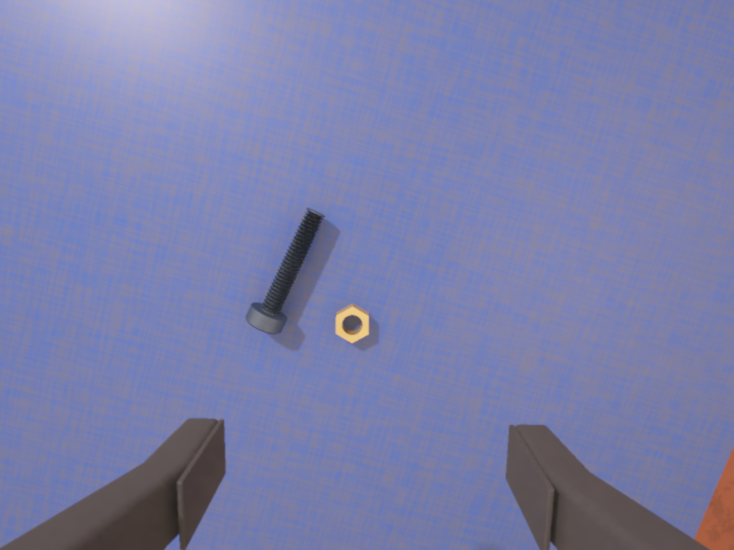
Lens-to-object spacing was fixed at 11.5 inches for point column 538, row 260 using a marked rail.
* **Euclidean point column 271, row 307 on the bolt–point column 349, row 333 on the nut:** 1.9 inches
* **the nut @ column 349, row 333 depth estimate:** 11.4 inches
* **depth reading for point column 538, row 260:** 11.5 inches
